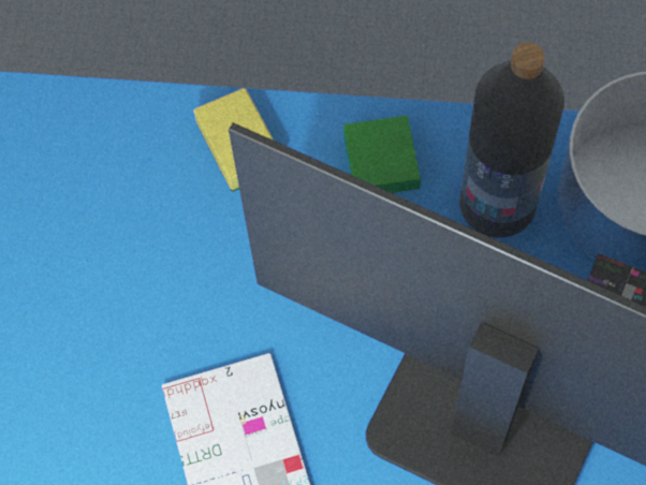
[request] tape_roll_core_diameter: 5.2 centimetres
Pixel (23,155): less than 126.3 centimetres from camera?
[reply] No.
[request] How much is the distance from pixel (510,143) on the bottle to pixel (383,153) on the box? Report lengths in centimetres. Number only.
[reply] 24.6
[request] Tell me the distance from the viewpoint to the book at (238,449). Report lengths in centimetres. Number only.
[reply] 141.9
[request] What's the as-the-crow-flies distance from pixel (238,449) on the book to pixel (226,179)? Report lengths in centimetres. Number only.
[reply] 31.2
